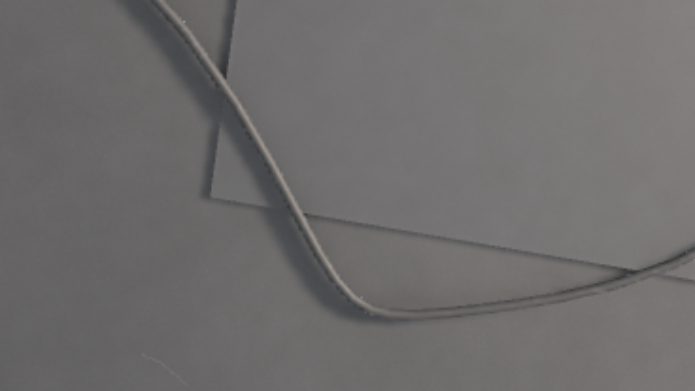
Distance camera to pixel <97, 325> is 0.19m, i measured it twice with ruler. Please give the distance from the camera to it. It's 0.19m away.
